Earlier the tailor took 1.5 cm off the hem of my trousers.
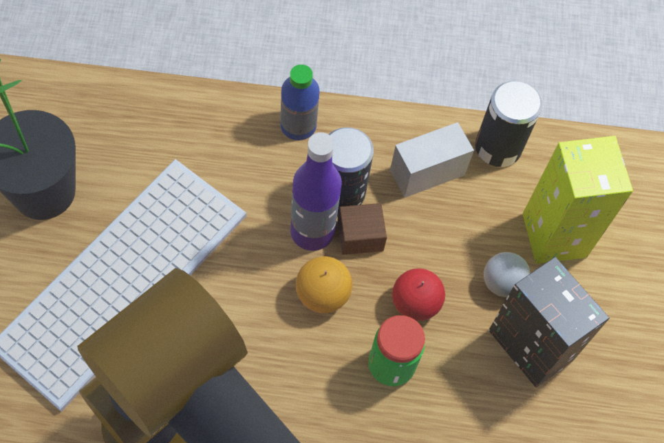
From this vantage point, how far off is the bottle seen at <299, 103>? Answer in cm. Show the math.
Real span ≈ 5.0 cm
Opposite edges: (281, 100), (318, 103)
Apparent span = √((318 - 281)² + (103 - 100)²) = 37 px
Focal length ≈ 1030 px
Distance = focal length · real span / apparent span = 1030 · 5.0 / 37 = 139.2 cm
